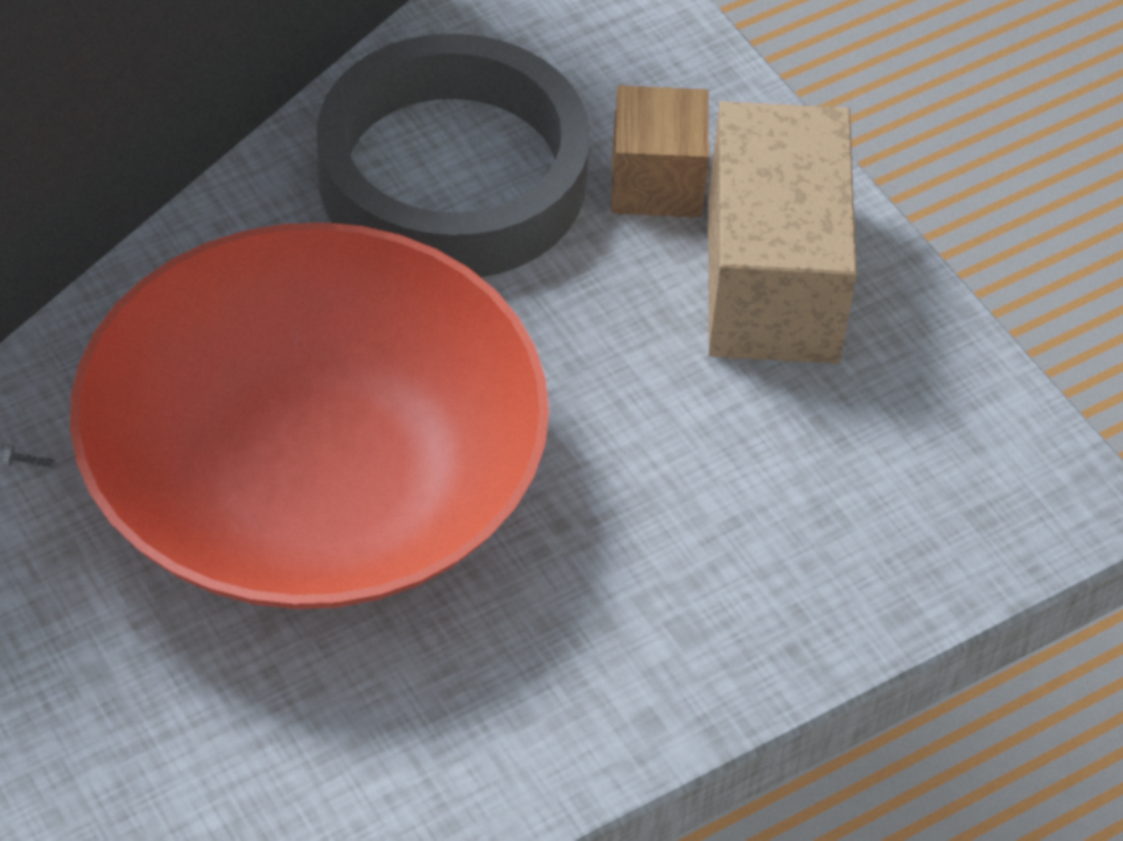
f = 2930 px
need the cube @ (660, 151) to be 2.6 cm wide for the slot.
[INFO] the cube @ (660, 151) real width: 3.3 cm
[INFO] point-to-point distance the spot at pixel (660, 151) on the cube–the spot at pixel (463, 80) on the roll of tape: 8.9 cm
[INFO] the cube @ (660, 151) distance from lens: 101.2 cm
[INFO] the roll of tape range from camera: 106.3 cm
